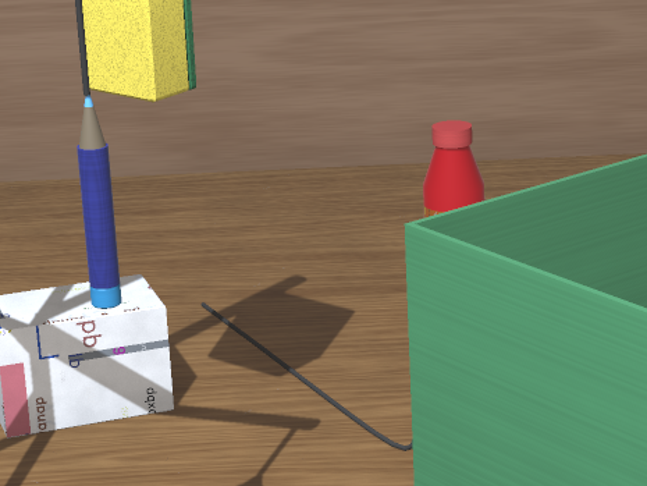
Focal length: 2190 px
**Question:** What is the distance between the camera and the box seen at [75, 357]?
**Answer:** I'd estimate 150.3 cm.

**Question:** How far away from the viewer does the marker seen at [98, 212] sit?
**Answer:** I'd estimate 114.4 cm.

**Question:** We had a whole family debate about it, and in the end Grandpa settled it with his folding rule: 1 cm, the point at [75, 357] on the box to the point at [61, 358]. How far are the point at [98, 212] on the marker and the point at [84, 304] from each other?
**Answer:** It comes to 40.2 cm.

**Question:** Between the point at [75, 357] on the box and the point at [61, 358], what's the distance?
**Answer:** Straight line: 1 cm.

